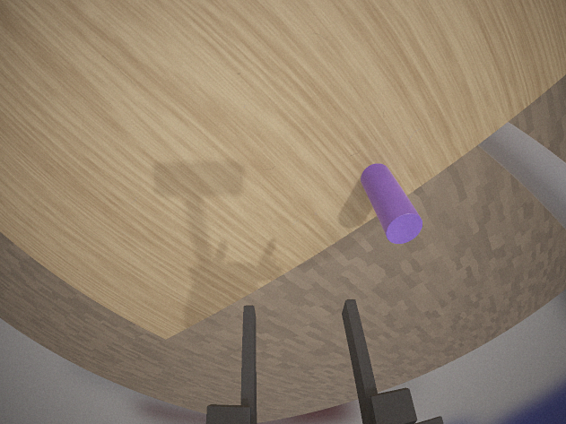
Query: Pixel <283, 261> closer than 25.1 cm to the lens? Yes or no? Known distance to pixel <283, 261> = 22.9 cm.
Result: yes
